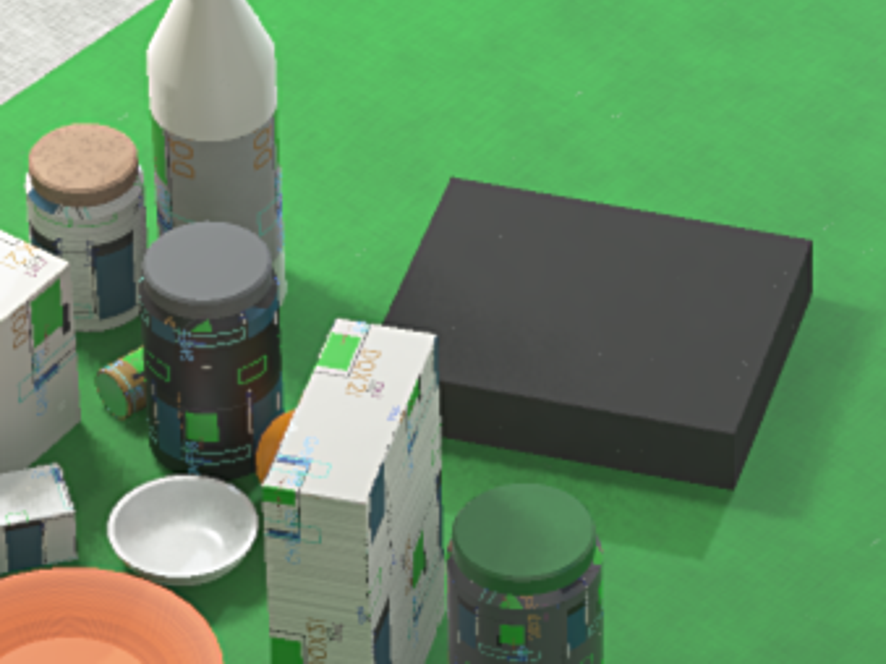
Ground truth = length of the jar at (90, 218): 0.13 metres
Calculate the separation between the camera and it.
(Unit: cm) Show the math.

True span ≈ 13.0 cm, as given
Opposite edges: (81, 124), (94, 330)
Span in the image = √((94 - 81)² + (330 - 124)²) = 206 px
Focal length ≈ 6940 px
Distance = focal length · true span / span in the image = 6940 · 13.0 / 206 = 438.0 cm
